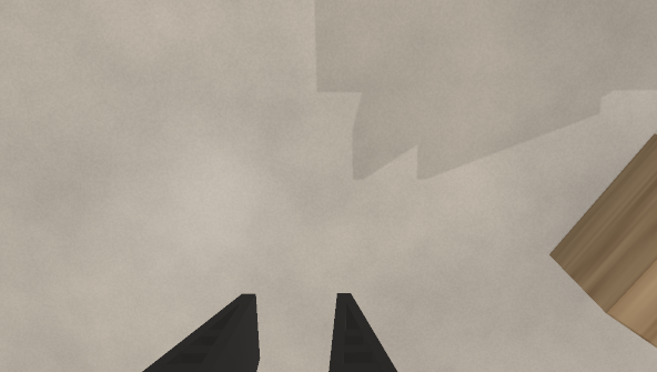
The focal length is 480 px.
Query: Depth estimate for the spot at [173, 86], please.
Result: Its depth is about 157 millimetres.
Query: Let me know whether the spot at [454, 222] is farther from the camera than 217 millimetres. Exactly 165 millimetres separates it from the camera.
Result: nope
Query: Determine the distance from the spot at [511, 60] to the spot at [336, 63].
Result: It comes to 55 millimetres.
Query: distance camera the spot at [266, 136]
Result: Depth: 160 millimetres.
